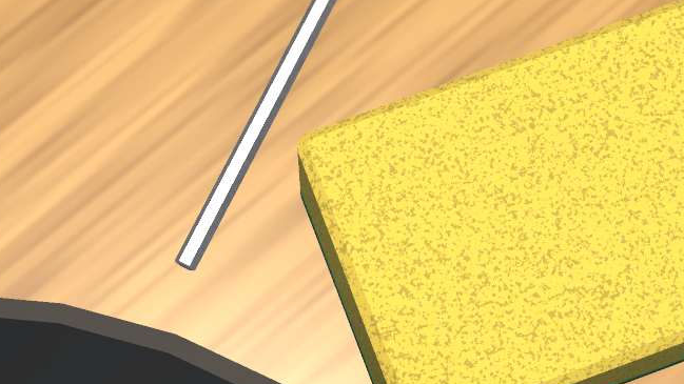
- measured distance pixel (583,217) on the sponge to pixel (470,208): 0.02 m
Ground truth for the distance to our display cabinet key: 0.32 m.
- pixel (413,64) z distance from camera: 0.42 m
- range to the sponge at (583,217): 0.37 m
